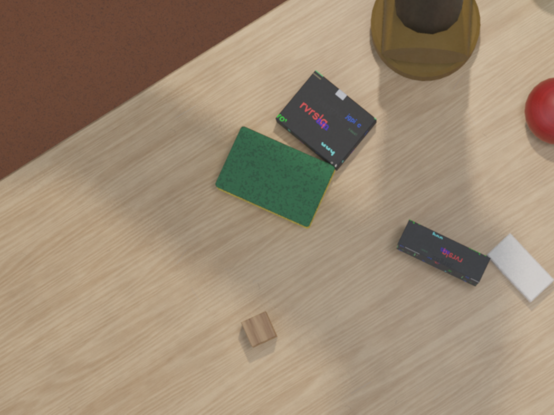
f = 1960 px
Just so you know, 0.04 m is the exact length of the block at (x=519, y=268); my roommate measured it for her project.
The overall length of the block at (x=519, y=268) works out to 0.04 m.
